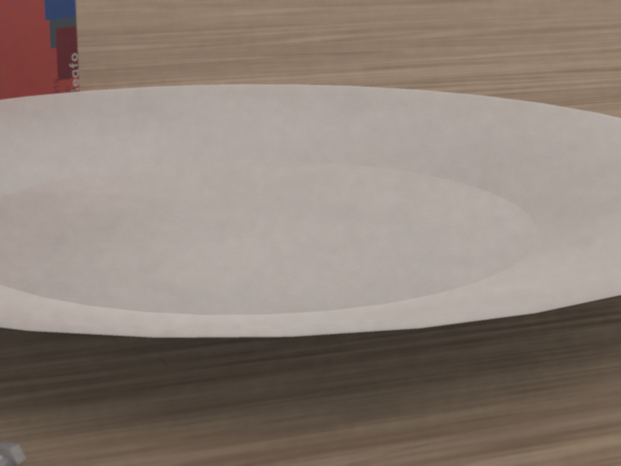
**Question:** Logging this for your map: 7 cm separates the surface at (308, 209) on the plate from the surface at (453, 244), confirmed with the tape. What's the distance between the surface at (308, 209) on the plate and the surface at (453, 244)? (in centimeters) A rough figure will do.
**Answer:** 7 cm, going by the figure you gave.

